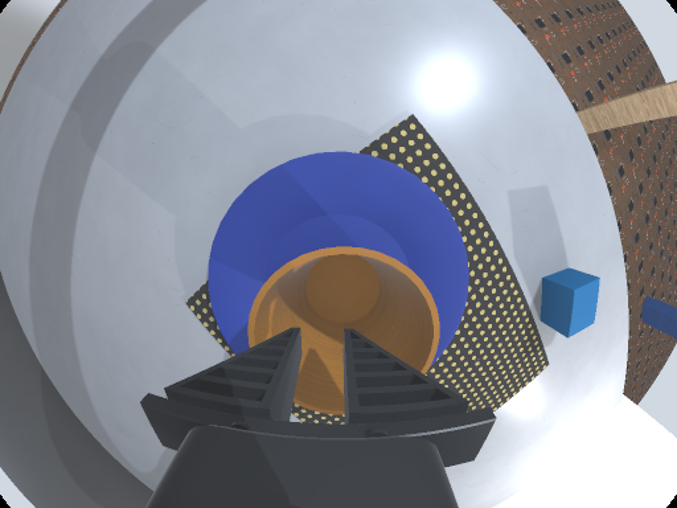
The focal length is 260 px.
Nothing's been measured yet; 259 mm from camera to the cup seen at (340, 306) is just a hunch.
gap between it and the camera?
193 mm
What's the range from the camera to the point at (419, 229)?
180 mm
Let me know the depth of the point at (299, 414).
221 mm
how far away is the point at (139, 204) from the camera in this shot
190 mm
